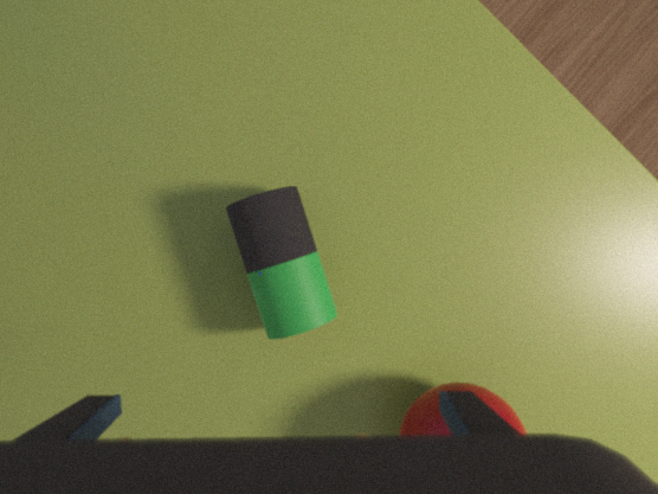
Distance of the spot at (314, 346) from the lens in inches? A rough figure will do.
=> around 9 inches
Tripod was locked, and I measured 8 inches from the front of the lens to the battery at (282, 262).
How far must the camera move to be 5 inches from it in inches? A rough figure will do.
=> 3 inches
